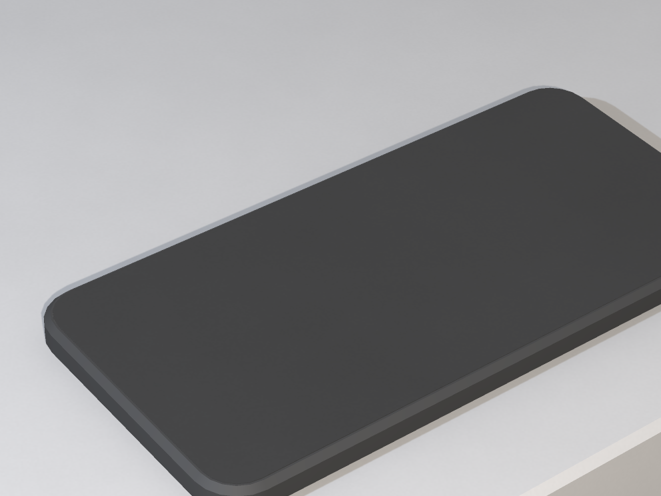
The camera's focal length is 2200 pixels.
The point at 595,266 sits 50.3 cm from the camera.
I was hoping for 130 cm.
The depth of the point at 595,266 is 50.3 cm.
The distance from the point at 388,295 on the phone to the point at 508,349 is 3.1 cm.
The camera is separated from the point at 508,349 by 47.9 cm.
